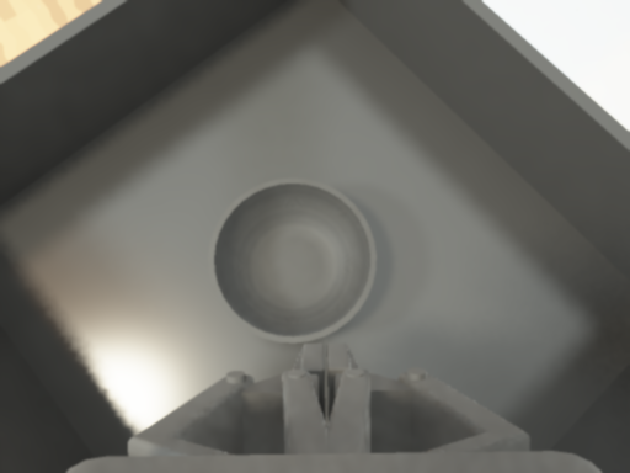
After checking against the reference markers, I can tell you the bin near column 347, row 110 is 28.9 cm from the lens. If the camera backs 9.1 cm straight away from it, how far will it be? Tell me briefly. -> That would be 38 cm.
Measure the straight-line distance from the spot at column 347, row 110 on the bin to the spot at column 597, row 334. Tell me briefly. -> 19.3 cm
